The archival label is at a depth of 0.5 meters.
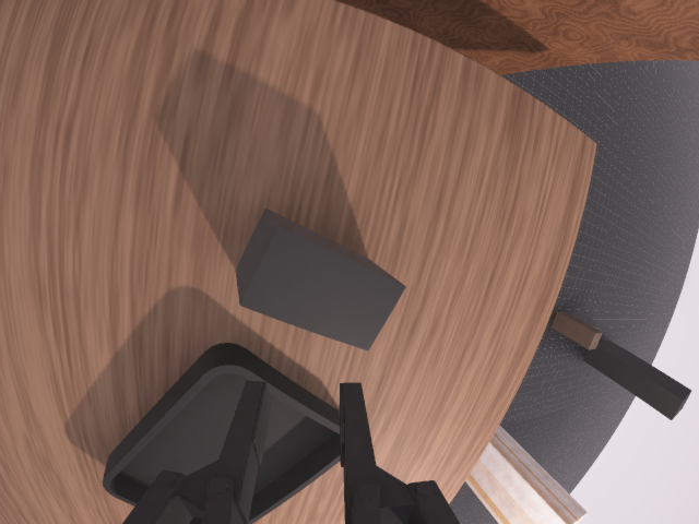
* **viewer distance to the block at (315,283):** 0.19 meters.
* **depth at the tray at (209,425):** 0.26 meters.
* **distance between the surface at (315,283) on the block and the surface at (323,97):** 0.13 meters.
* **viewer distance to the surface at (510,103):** 0.27 meters.
